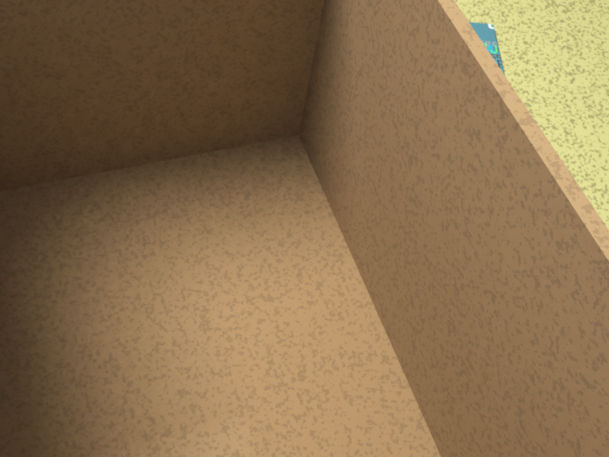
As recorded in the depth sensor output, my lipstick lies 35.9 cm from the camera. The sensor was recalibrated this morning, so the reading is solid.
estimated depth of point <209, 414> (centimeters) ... 32.2
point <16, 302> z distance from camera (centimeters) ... 33.9
